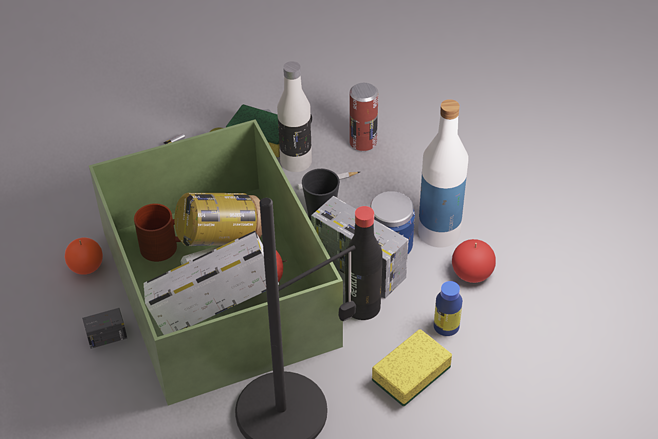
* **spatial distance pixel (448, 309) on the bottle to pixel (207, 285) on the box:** 0.39 m
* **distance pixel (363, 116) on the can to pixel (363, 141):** 0.06 m
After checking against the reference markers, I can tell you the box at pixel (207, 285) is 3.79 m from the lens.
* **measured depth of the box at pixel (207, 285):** 3.79 m
